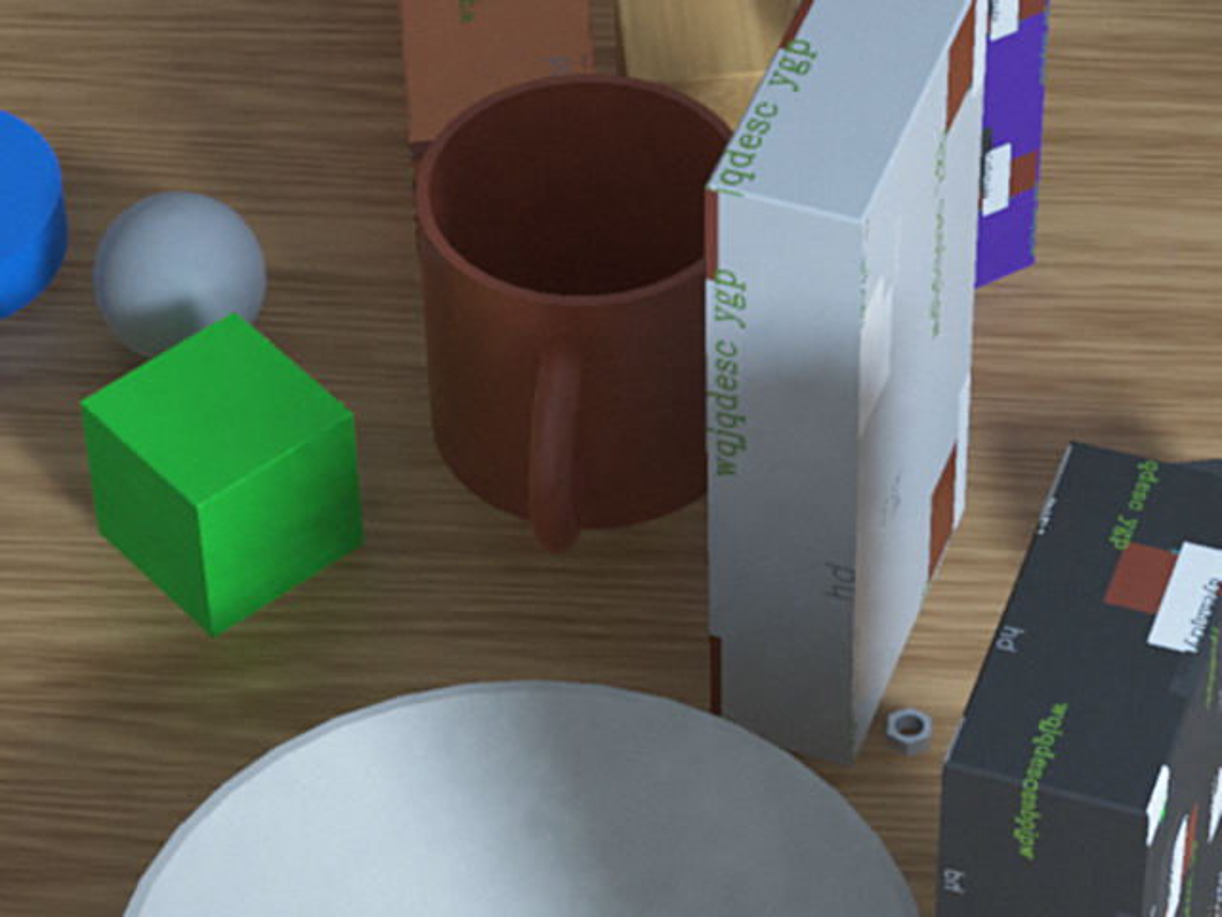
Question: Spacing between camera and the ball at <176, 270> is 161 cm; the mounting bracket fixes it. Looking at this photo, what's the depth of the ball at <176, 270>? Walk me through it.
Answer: Distance from the camera ≈ 161.0 cm (as stated)
So the depth is 161.0 cm.
